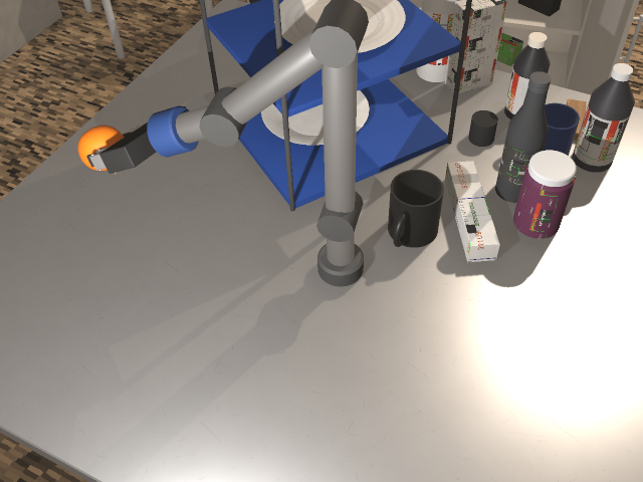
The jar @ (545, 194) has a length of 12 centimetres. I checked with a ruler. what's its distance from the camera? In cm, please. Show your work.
Actual span = 12.0 cm (from the question)
Endpoints: (529, 236), (557, 151)
Span in pixels = √((557 − 529)² + (236 − 151)²) = 89 px
Focal length ≈ 730 px
Depth = focal length × actual span / span in pixels = 730 × 12.0 / 89 = 98.4 cm
